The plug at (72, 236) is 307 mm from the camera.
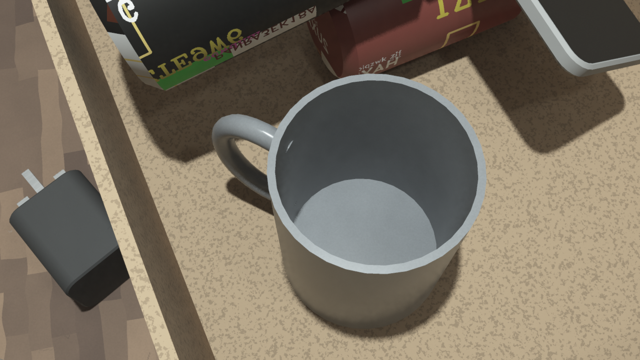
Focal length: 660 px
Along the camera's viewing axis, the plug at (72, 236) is 307 mm out.
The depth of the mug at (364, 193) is 349 mm.
